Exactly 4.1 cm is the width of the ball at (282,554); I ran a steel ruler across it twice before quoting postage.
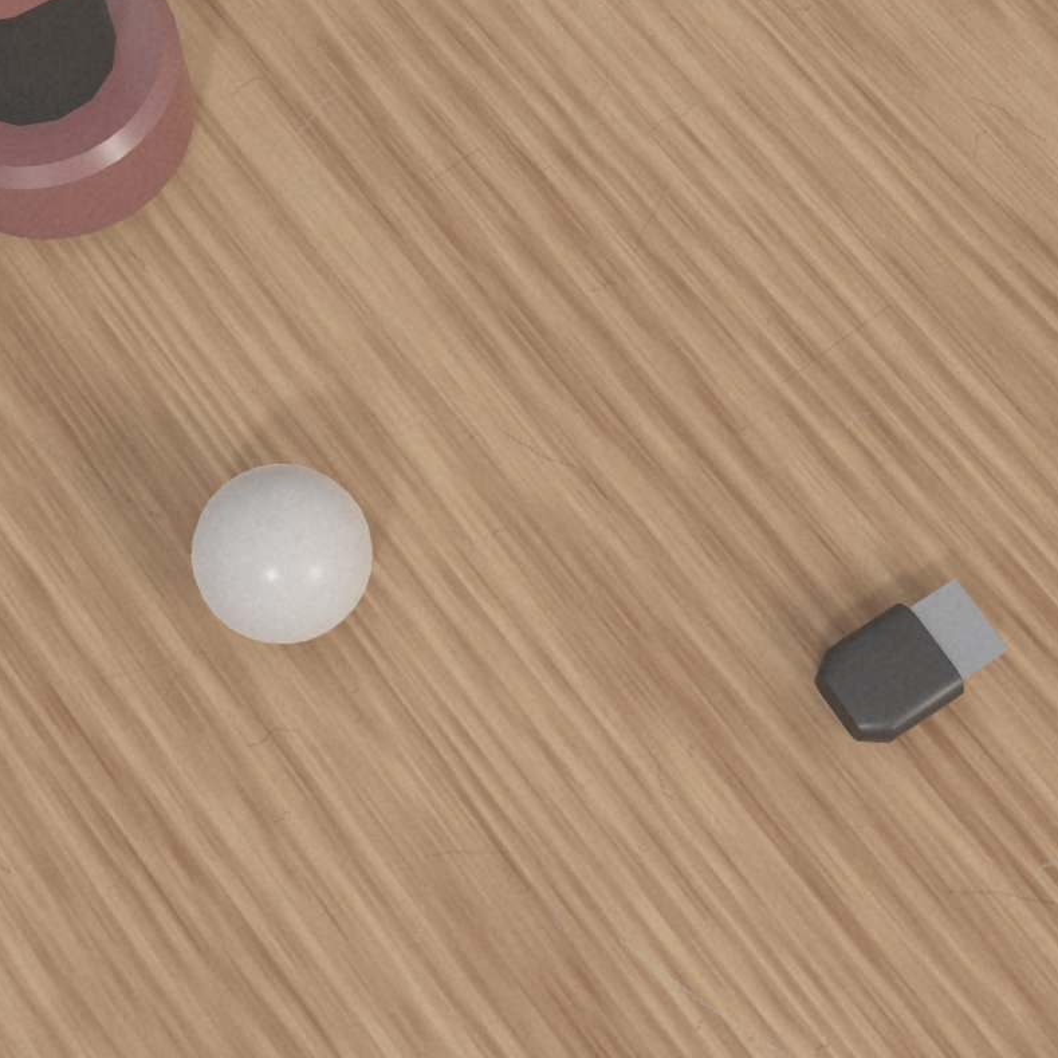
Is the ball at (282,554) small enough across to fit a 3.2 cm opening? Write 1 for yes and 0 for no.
0
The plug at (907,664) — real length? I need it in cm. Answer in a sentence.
It's 4.4 cm long.
